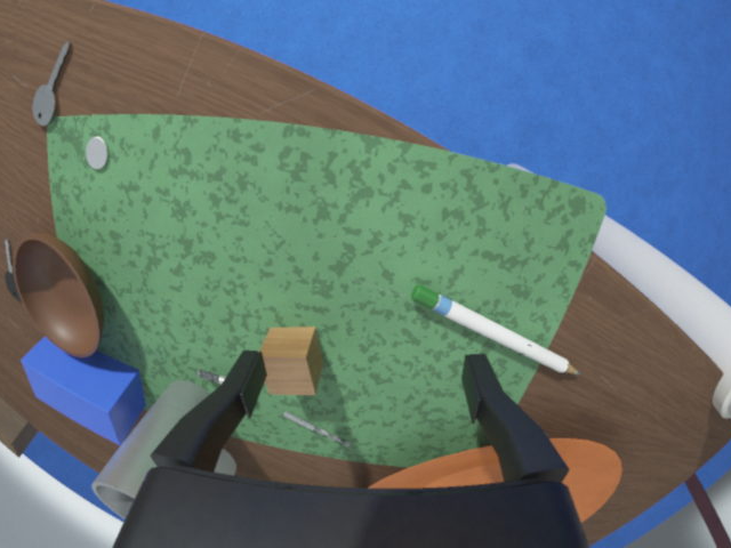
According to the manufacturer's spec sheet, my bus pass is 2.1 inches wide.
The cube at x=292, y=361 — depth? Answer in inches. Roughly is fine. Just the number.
7
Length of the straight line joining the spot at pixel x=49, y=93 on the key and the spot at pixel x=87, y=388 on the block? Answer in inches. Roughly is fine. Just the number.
8
